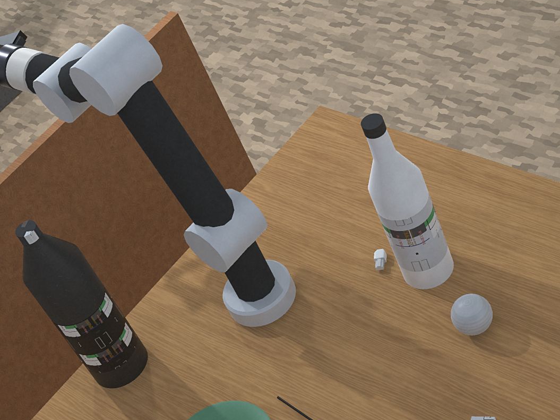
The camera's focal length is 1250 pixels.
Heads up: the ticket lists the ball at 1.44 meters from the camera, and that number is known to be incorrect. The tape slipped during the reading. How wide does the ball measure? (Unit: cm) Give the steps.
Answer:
Distance from the camera ≈ 169.1 cm
Edges: (451, 314), (492, 314)
Span in the image = 492 - 451 = 41 px
Actual span = distance from the camera · span in the image / focal length = 169.1 · 41 / 1250 = 5.5 cm
